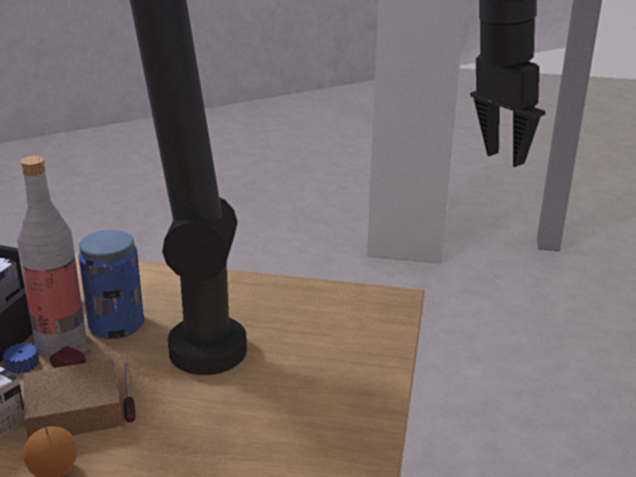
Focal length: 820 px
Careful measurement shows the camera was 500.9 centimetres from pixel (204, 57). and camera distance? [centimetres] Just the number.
500.9
